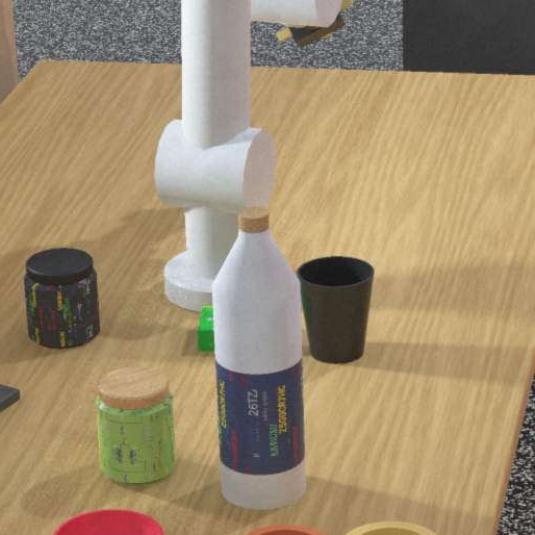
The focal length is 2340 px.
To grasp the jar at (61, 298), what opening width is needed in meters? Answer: 0.08
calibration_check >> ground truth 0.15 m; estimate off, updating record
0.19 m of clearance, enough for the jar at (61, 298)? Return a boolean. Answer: true
